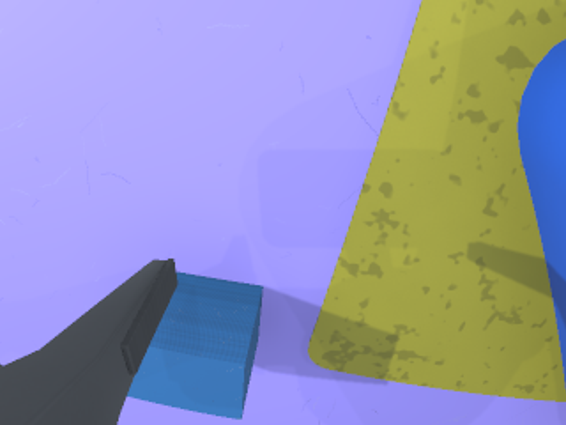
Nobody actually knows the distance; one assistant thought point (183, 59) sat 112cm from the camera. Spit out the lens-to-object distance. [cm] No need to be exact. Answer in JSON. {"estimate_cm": 14}
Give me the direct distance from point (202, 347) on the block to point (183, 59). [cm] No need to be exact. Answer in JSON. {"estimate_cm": 9}
